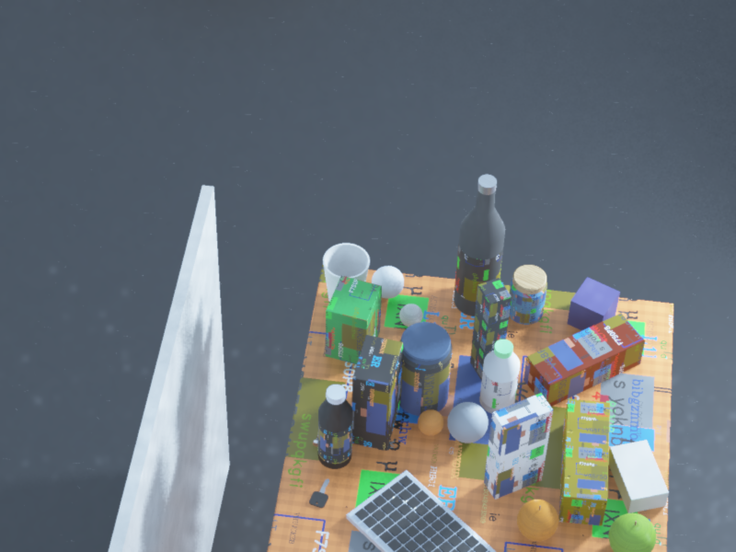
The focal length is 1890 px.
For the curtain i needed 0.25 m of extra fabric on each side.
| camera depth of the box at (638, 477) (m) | 3.02 |
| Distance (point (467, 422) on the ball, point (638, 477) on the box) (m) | 0.29 |
